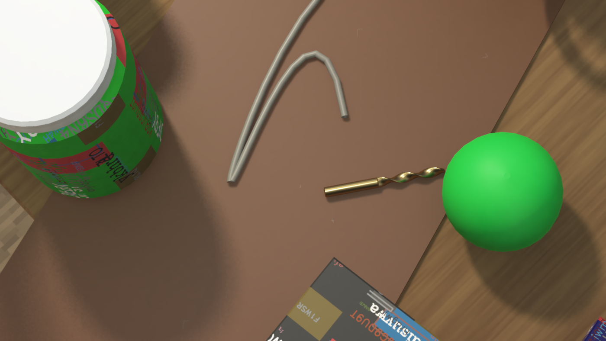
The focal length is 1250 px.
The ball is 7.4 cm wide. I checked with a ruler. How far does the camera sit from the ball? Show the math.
Real span: about 7.4 cm (from the question)
Edge pixels: (460, 149), (544, 234)
Apparent span = sqrt((544 - 460)^2 + (234 - 149)^2) = 120 px
Distance from the camera = focal length * real span / apparent span = 1250 * 7.4 / 120 = 77.1 cm
